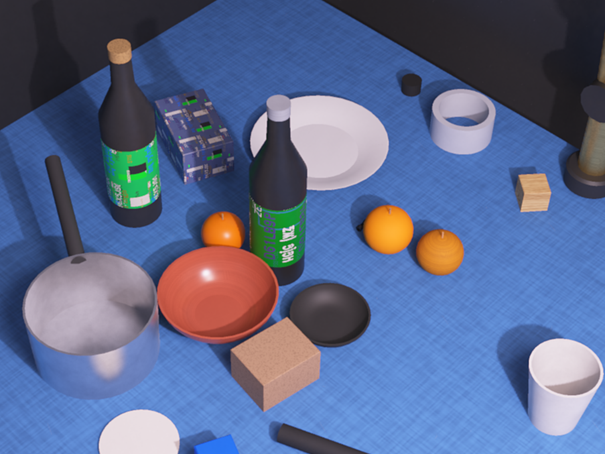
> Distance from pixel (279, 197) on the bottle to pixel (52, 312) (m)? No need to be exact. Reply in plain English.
0.3 m or so.
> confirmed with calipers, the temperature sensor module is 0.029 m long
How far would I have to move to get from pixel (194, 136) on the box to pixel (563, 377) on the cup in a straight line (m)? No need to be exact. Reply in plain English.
Estimated: 0.6 m.
